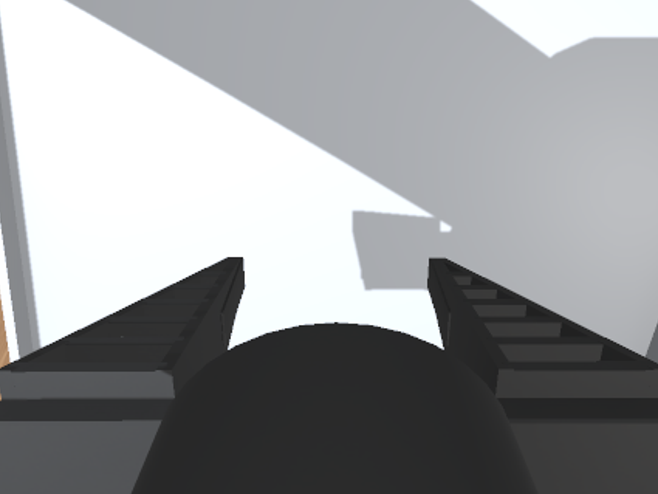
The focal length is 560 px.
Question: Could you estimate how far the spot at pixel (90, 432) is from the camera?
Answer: 3.6 inches

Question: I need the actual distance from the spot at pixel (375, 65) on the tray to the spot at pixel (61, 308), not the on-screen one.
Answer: 7.1 inches

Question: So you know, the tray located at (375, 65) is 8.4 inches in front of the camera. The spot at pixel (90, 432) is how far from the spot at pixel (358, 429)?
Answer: 2 inches

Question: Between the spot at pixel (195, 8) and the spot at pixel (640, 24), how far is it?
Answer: 6.6 inches

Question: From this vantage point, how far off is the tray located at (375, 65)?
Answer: 8.4 inches

